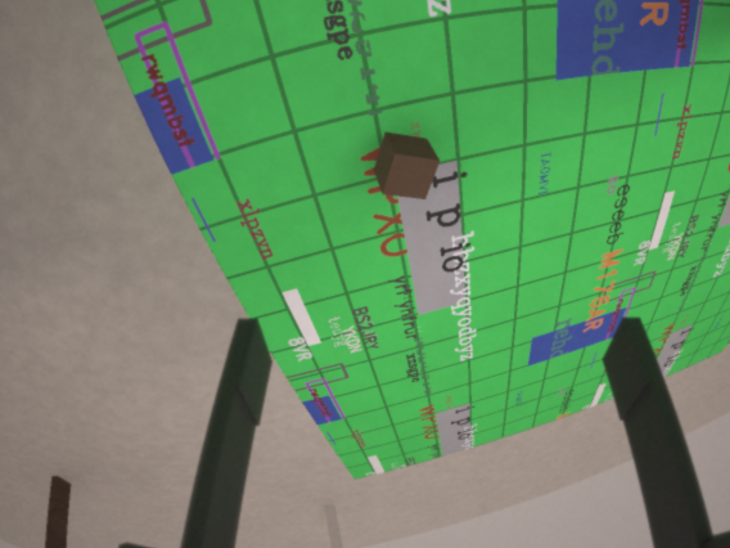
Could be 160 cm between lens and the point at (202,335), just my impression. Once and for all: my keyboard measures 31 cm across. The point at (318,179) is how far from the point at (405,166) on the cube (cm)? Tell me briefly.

Approximately 6.8 cm.

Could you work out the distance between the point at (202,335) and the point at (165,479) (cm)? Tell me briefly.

Around 134 cm, point to point.

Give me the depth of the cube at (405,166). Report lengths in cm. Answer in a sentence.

It's 30 cm away.

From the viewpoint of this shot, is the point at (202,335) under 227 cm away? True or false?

True.

